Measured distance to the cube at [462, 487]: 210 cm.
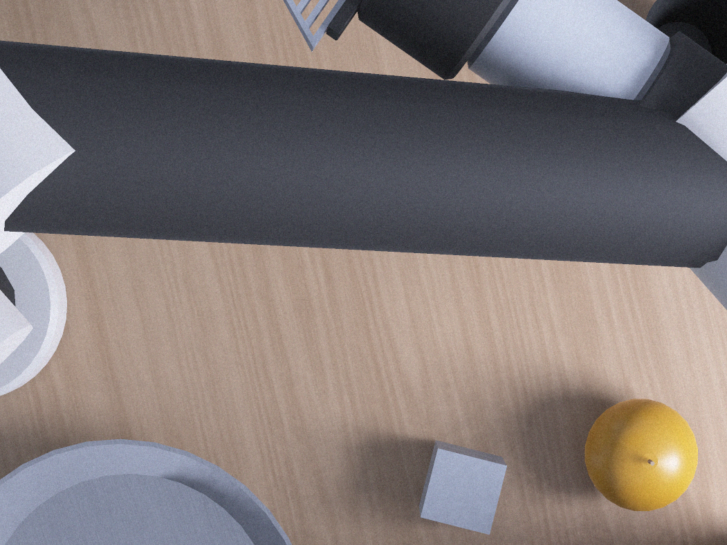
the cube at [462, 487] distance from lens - 210 cm
